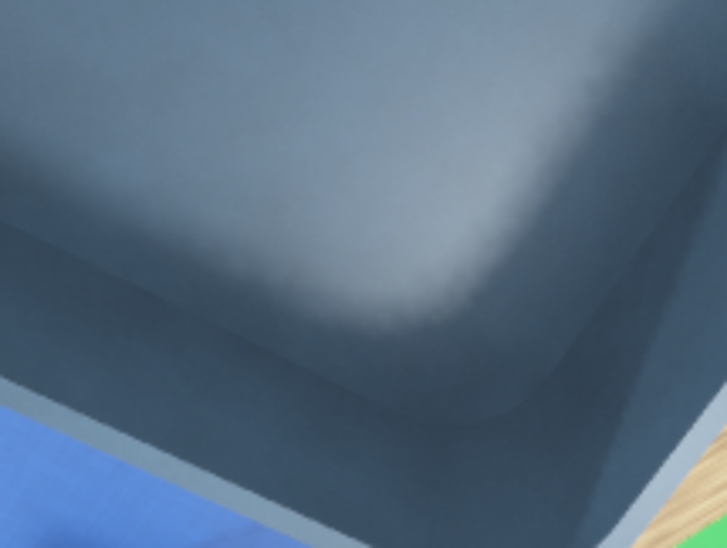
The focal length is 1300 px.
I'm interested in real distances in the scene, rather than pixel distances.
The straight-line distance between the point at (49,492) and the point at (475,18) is 20.1 centimetres.
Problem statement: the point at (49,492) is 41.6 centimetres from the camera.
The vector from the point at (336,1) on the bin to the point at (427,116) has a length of 4.3 centimetres.
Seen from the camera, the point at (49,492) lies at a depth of 41.6 centimetres.
